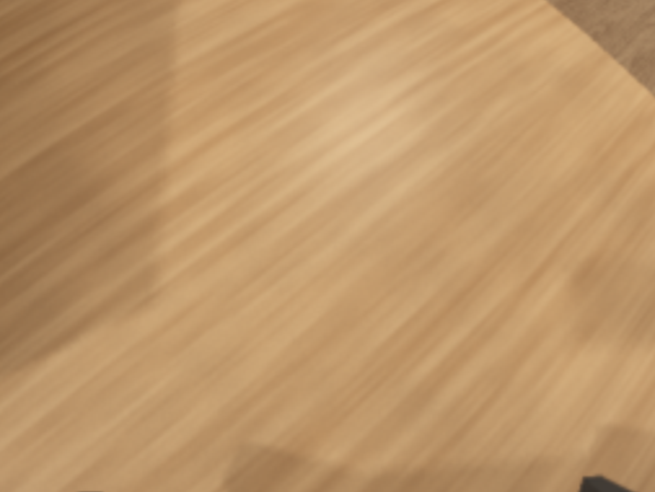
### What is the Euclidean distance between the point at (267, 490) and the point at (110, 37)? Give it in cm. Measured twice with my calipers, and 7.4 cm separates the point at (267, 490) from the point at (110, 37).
The segment joining the point at (267, 490) and the point at (110, 37) has a length of 7.4 cm.

